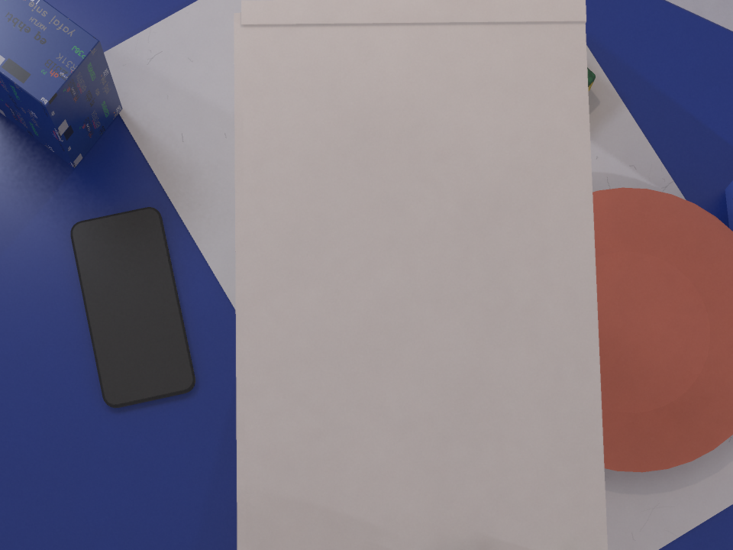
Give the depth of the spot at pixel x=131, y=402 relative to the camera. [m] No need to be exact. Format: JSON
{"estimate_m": 1.5}
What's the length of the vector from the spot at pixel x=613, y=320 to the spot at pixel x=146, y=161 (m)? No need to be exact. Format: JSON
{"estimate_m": 0.4}
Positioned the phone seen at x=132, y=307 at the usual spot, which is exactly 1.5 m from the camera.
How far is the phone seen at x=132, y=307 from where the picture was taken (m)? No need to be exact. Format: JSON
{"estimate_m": 1.5}
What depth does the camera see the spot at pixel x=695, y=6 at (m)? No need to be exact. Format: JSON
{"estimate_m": 2.2}
